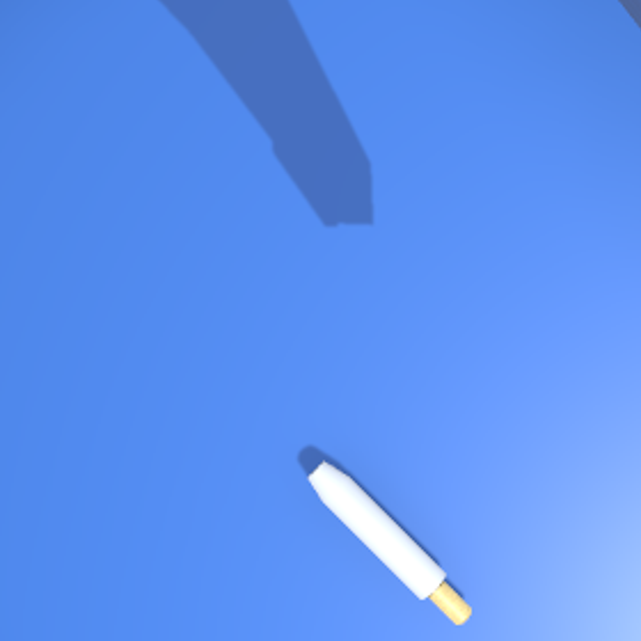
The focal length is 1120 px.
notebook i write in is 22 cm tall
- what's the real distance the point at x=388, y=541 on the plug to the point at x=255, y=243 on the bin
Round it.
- About 8 cm
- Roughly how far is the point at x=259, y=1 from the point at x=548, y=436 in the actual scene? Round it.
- About 12 cm
